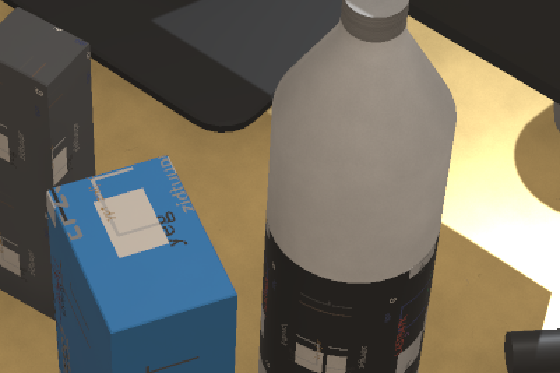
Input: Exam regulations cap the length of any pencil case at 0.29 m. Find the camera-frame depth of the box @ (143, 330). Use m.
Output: About 1.036 m.
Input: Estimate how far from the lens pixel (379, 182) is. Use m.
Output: About 1.005 m.
